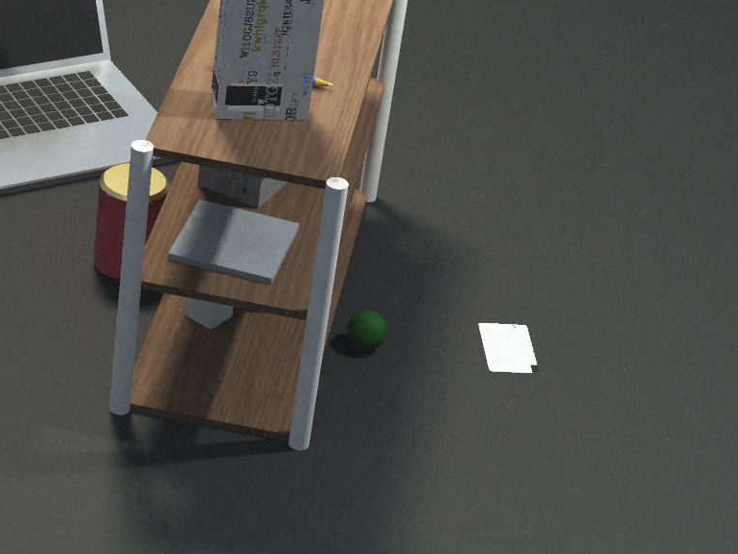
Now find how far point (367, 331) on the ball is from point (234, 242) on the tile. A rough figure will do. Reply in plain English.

Close to 0.2 m.

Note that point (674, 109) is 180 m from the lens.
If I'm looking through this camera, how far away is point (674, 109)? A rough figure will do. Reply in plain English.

About 2.8 m, going by the photo. Is 180 m a typo?

